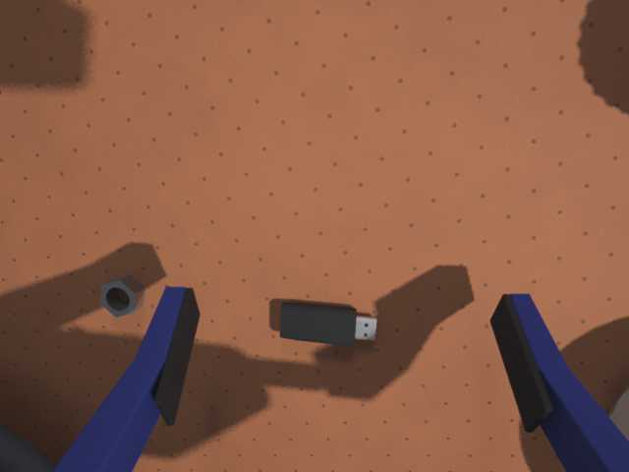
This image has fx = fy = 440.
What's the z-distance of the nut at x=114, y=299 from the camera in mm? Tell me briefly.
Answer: I'd estimate 162 mm.
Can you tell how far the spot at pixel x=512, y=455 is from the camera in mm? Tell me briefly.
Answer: That's 159 mm.
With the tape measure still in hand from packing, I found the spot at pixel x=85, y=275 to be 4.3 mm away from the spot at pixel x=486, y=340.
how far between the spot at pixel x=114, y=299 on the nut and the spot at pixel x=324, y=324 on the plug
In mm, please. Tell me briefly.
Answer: Roughly 78 mm in a straight line.
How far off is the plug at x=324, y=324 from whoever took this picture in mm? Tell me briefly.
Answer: 148 mm, roughly.
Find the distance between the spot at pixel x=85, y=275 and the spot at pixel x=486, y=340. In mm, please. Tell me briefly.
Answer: It looks closer to 145 mm, so I'd double-check that 4.3 mm.
